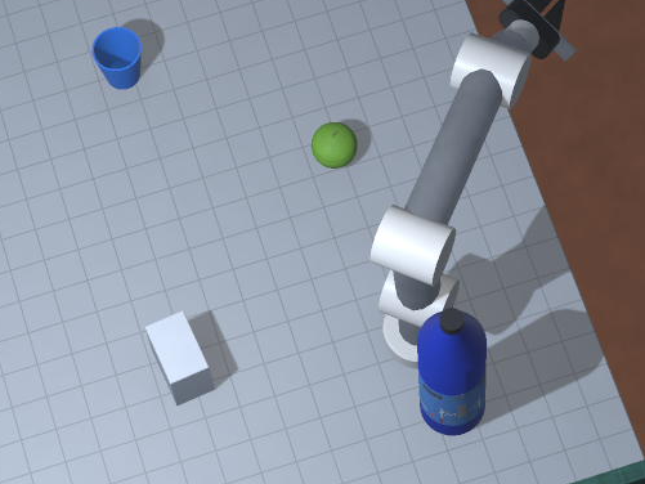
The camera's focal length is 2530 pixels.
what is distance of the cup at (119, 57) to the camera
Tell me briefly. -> About 3.63 metres.
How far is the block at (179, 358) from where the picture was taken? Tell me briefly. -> Close to 3.36 metres.
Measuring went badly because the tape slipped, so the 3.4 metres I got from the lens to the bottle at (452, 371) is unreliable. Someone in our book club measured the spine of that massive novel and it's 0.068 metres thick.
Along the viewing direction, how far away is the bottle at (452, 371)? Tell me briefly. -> Roughly 3.17 metres from the viewpoint.
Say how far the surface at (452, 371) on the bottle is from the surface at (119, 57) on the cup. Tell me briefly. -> The distance is about 0.78 metres.
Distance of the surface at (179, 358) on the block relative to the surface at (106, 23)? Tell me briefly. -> Estimated: 0.58 metres.
